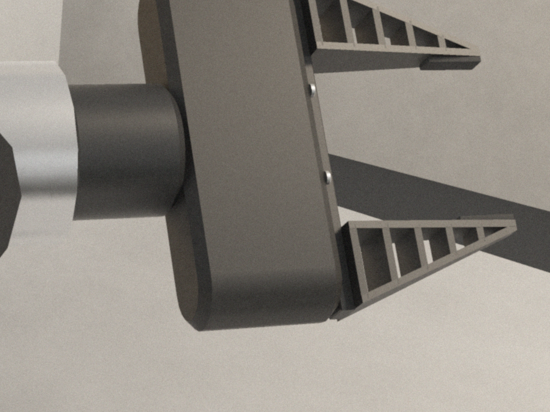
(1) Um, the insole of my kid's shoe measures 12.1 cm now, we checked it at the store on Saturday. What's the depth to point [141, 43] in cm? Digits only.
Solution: 63.4
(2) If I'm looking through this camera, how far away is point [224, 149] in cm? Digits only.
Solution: 60
